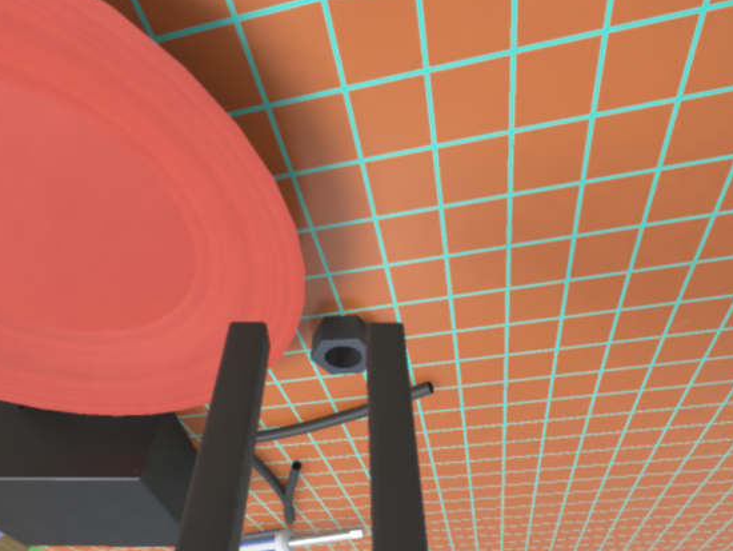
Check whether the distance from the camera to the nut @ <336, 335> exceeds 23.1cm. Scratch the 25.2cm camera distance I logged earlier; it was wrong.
No
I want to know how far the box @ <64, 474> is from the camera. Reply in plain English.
21.5cm or so.
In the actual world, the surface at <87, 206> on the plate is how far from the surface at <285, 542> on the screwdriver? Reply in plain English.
Looks like 34.4cm.
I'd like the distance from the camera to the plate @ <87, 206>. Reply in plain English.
Roughly 15.3cm from the viewpoint.
